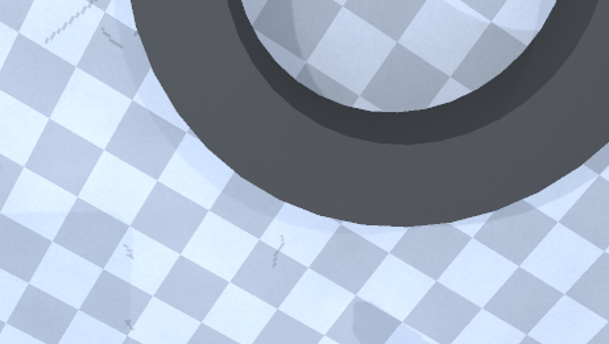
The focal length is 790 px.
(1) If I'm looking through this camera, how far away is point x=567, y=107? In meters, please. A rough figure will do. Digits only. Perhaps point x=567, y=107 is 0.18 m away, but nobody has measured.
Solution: 0.17
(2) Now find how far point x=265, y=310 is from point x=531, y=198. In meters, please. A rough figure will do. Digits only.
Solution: 0.08
